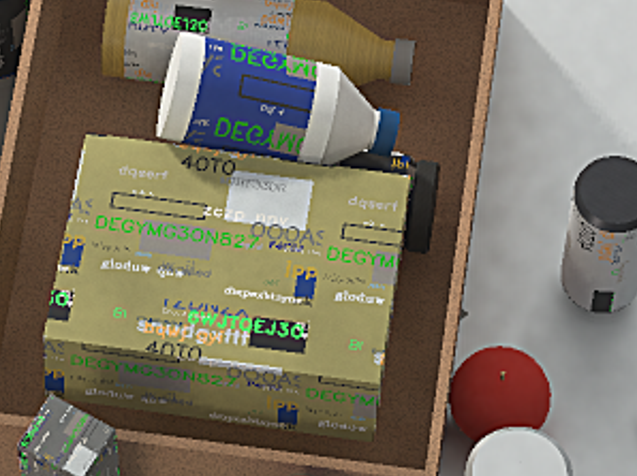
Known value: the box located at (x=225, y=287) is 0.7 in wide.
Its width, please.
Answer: Roughly 0.7ft. The 0.7 in figure must have the wrong number or unit.
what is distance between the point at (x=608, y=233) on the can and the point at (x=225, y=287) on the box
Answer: About 0.8ft
